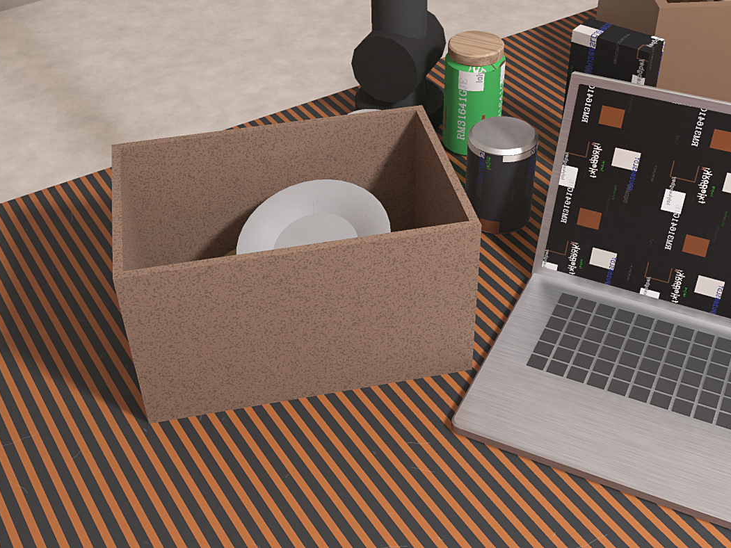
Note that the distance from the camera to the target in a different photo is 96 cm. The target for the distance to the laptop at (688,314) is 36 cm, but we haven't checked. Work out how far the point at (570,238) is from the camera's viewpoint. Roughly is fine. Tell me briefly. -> 97 cm, roughly.
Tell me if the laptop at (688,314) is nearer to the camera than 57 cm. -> no
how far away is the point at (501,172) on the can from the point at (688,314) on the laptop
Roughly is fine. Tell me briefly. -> ~23 cm
